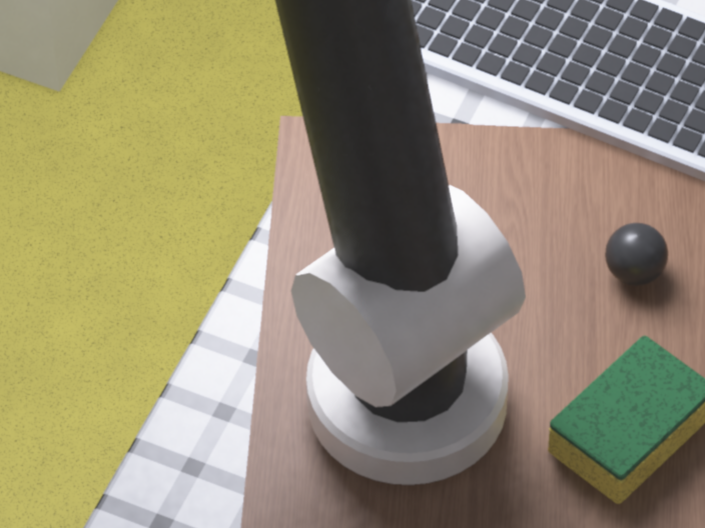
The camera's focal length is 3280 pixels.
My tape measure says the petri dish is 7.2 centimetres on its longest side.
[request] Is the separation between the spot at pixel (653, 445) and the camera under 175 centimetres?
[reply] No.
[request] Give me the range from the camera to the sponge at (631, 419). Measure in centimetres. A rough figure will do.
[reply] 212 centimetres.
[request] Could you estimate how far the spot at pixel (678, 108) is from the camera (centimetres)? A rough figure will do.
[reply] 230 centimetres.
